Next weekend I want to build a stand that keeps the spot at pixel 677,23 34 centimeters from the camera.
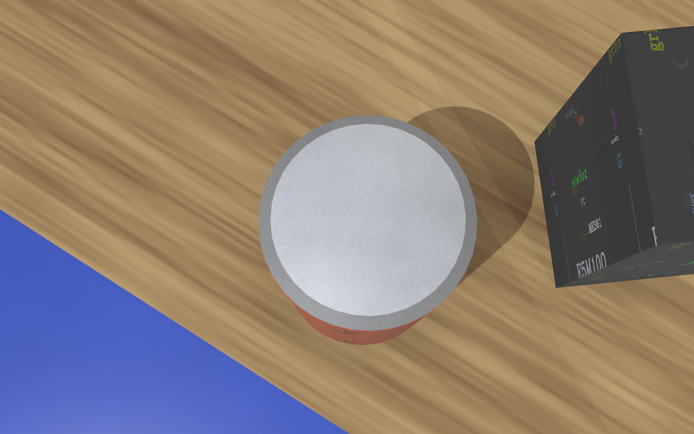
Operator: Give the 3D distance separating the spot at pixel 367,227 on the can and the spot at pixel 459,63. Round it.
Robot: 16 centimeters.
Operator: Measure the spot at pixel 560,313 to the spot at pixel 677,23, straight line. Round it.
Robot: 15 centimeters.
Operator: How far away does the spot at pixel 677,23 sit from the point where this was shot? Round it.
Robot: 39 centimeters.
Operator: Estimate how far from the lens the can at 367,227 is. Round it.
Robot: 25 centimeters.
